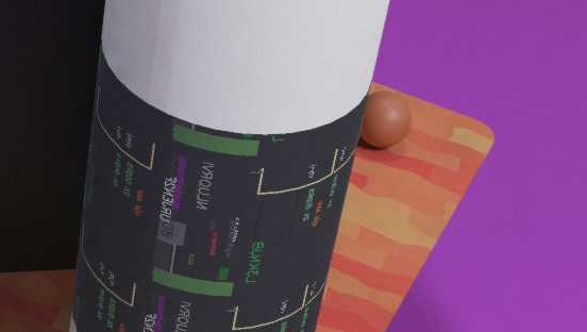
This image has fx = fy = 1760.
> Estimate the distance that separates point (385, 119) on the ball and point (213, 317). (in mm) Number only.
231
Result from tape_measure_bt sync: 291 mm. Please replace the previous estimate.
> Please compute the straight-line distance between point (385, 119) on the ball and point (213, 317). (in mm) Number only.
291
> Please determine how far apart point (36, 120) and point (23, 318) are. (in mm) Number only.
101
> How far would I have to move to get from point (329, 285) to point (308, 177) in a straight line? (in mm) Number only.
221
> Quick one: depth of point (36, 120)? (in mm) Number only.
827
